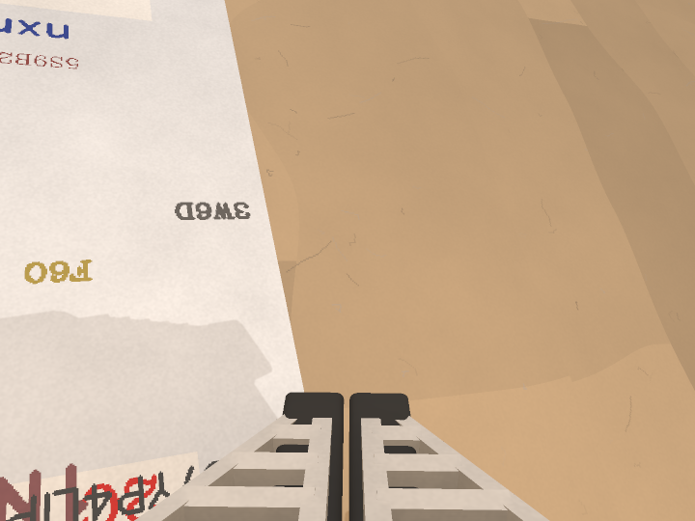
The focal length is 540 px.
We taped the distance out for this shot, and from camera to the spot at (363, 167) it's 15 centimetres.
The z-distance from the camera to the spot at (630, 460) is 13 centimetres.
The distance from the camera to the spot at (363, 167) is 15 centimetres.
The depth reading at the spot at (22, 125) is 12 centimetres.
